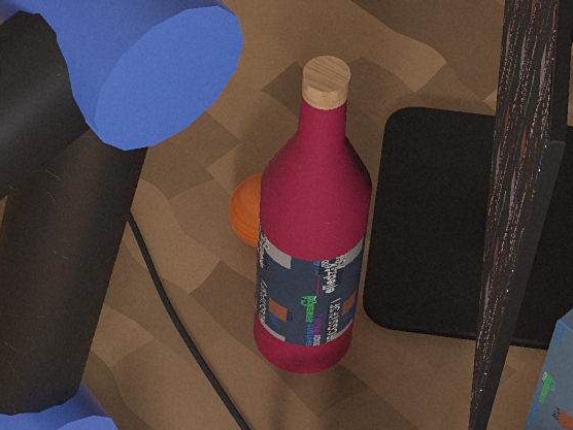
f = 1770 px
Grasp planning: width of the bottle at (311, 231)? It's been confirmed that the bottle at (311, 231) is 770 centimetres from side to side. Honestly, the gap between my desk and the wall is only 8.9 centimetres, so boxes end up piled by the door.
About 7 centimetres, going by the photo. Is 770 centimetres a typo?
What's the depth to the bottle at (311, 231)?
119 centimetres
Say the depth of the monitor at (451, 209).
141 centimetres
